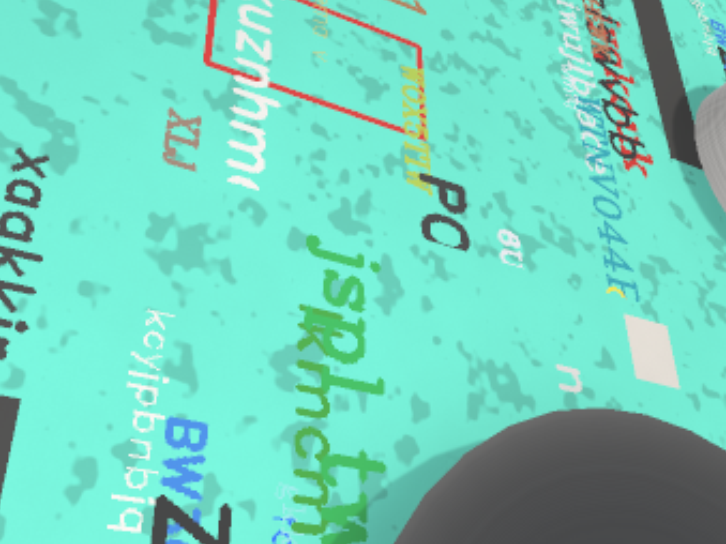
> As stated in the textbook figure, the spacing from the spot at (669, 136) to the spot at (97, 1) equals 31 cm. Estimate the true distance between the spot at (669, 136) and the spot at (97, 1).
31 cm
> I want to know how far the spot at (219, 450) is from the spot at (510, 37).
27.8 cm
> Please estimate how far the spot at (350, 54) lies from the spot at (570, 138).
12.4 cm
